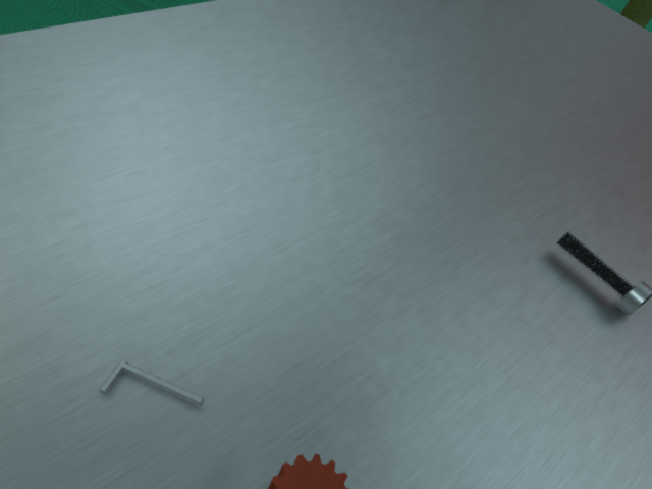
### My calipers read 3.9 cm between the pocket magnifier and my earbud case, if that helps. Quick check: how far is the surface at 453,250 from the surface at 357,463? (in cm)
16 cm

